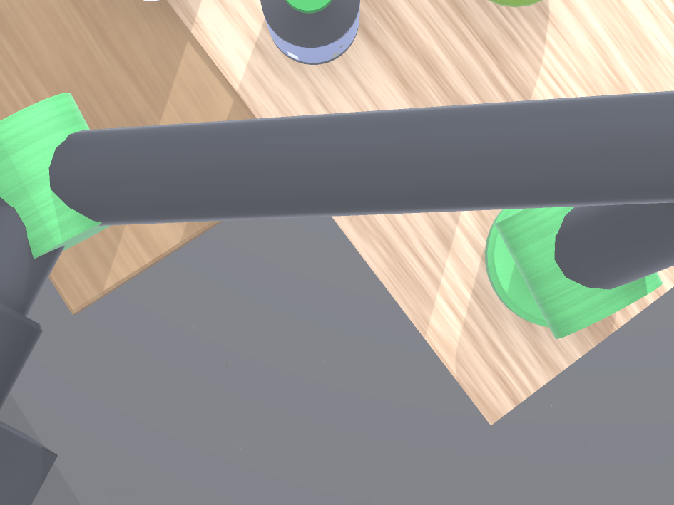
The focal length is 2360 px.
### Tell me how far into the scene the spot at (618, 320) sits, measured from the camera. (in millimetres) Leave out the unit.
1439

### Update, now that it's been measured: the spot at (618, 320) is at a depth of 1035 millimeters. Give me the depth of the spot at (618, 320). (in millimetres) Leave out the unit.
1035

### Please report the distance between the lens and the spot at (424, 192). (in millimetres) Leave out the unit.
812

